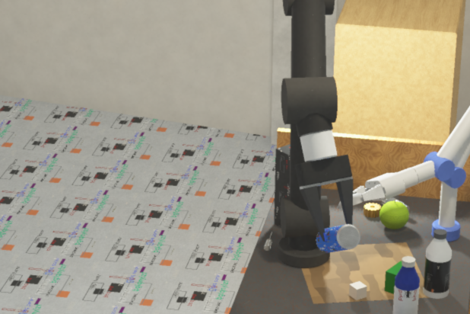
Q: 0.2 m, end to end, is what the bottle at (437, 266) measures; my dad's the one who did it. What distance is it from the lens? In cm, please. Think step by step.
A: Physical size = 20.0 cm, as given
Endpoints: (435, 298), (440, 229)
Size in the image = √((440 - 435)² + (298 - 229)²) = 69 px
Focal length ≈ 1550 px
Depth = focal length × physical size / size in the image = 1550 × 20.0 / 69 = 449.3 cm
